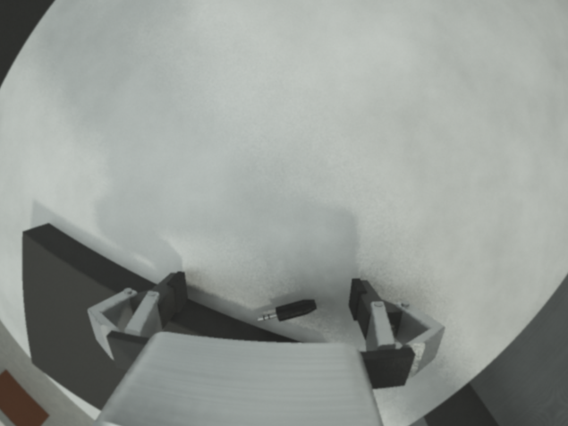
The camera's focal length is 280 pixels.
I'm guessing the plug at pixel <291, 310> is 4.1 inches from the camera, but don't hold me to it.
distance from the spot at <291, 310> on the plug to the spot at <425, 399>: 6.6 inches
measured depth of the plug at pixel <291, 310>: 6.7 inches
